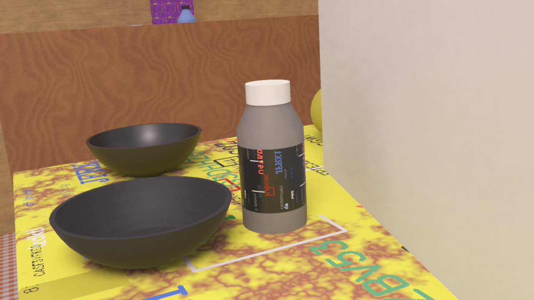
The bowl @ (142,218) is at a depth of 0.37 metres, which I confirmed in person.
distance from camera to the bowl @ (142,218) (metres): 0.37
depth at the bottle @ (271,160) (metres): 0.339
